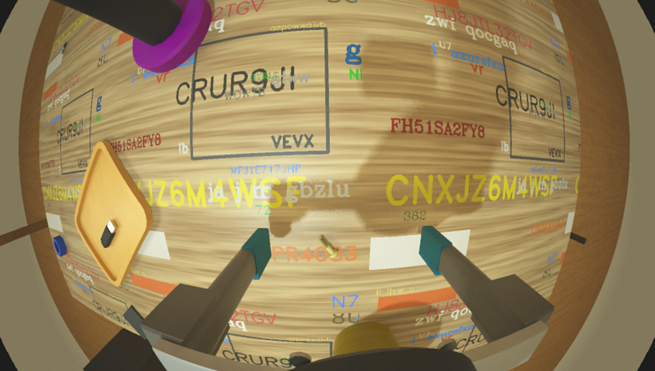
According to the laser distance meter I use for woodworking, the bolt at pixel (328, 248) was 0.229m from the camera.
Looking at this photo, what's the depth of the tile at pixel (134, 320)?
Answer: 0.26m
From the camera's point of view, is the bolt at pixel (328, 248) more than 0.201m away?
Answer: yes
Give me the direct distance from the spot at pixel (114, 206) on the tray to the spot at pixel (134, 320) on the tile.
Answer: 0.235m
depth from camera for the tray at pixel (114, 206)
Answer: 0.227m
